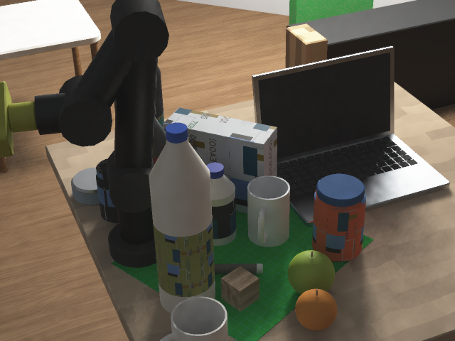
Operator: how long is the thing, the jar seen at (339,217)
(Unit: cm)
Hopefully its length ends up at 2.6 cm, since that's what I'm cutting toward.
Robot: 14.5 cm
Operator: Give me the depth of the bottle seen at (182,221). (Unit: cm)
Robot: 116.3 cm
